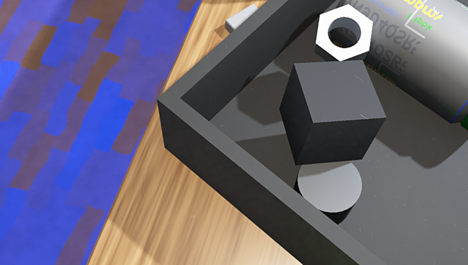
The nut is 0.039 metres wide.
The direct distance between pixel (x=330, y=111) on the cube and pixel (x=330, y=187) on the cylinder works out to 0.063 metres.
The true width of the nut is 0.039 metres.
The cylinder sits 0.405 metres from the camera.
